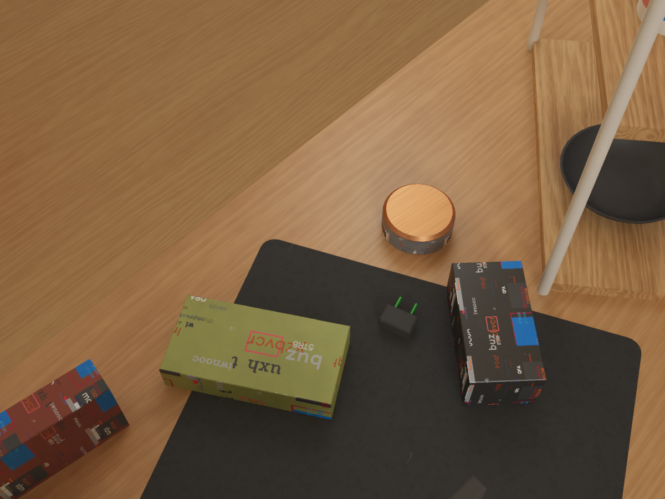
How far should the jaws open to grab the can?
8.3 centimetres
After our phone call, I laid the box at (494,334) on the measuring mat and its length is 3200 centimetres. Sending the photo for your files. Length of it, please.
That 3200 centimetres doesn't fit this picture. I'd estimate 14.9 centimetres.
